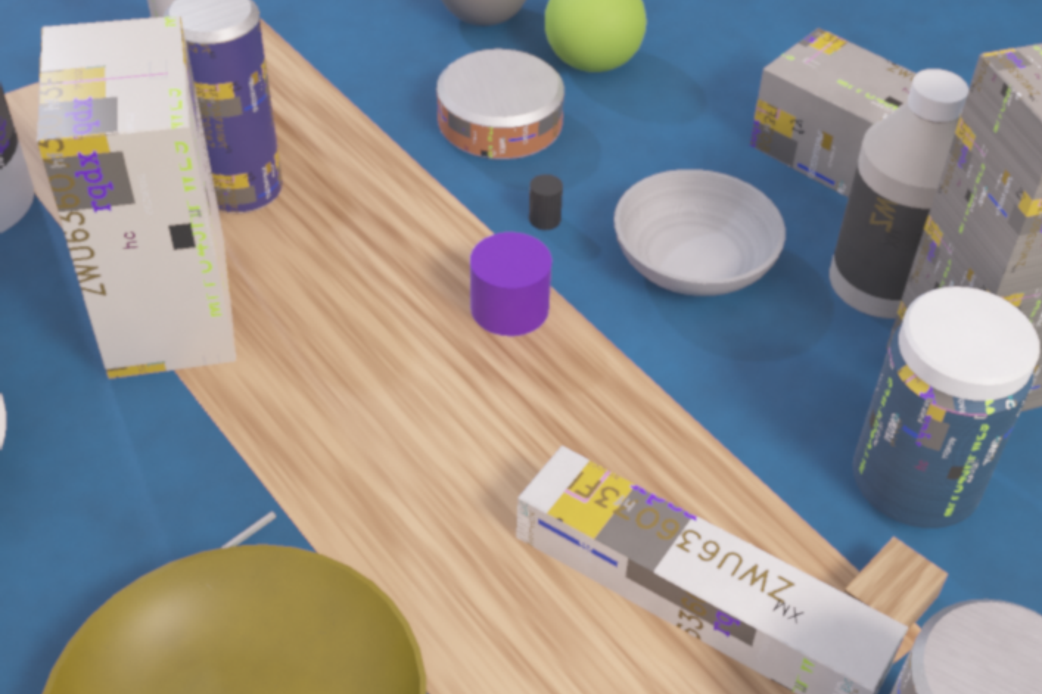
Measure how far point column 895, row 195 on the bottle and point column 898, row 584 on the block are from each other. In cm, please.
22.3
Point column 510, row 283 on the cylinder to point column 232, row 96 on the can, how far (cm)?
19.7
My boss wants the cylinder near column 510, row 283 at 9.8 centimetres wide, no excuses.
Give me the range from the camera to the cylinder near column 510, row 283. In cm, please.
75.7
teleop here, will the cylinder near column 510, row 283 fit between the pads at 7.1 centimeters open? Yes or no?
Yes
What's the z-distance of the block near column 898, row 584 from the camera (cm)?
65.6
